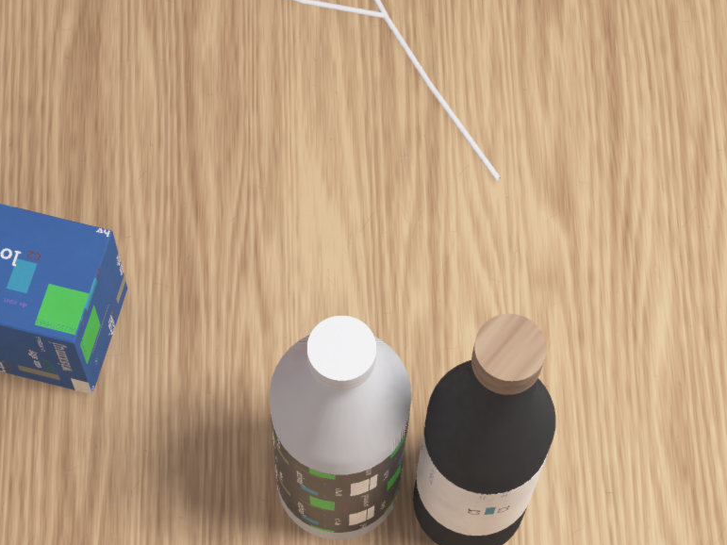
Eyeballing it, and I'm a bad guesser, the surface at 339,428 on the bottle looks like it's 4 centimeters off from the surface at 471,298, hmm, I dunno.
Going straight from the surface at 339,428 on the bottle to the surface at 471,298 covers 21.8 centimeters.
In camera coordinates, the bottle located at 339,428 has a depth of 80.7 centimeters.
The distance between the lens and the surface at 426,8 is 107.8 centimeters.
